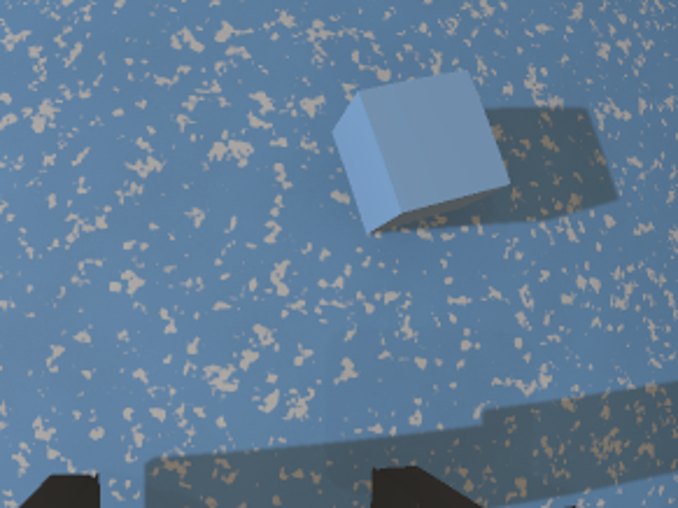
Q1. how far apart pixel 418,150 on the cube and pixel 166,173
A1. 0.071 meters

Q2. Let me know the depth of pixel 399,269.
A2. 0.181 meters

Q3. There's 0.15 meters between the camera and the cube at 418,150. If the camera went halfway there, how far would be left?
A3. 0.075 meters

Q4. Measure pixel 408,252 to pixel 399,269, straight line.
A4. 0.006 meters

